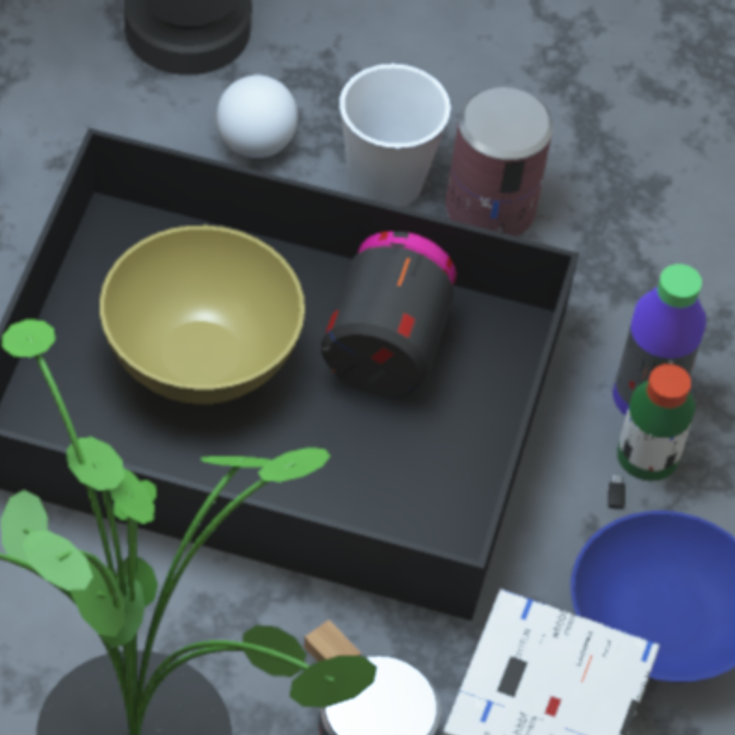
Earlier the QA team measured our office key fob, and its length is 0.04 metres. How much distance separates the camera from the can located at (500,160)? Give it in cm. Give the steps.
True span ~ 11.0 cm
Opposite edges: (485, 226), (512, 90)
Span in the image = sqrt((512 - 485)**2 + (226 - 90)**2) = 139 px
Focal length ~ 2480 px
Depth = focal length * true span / span in the image = 2480 * 11.0 / 139 = 196.3 cm
